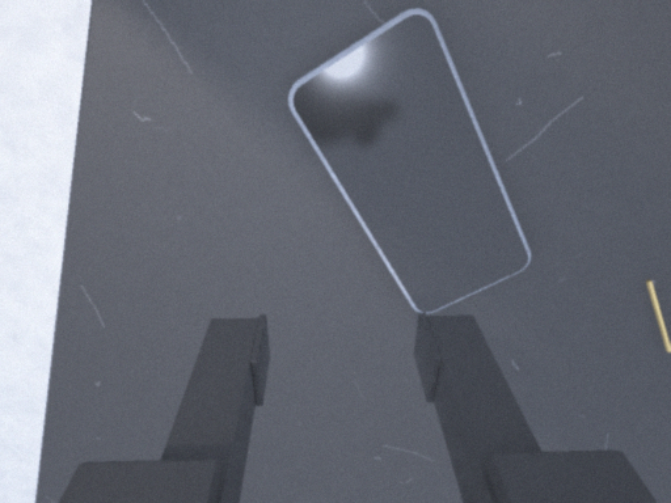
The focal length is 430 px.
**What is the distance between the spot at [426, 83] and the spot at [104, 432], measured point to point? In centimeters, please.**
30.8

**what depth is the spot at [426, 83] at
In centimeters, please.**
18.7

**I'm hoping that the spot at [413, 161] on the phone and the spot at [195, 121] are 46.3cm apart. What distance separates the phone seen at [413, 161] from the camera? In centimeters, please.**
20.4

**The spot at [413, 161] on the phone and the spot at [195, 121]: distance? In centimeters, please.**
10.5

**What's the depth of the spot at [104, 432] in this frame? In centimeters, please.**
30.1

